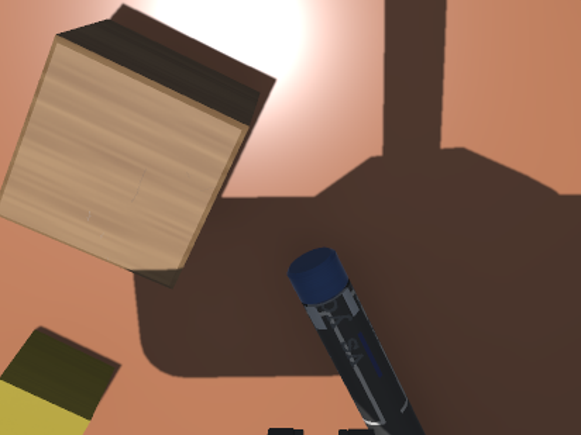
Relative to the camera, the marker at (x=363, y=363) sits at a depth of 7.6 inches.
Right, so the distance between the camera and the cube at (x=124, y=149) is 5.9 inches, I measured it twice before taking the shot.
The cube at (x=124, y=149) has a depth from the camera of 5.9 inches.
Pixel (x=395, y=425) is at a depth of 8.2 inches.
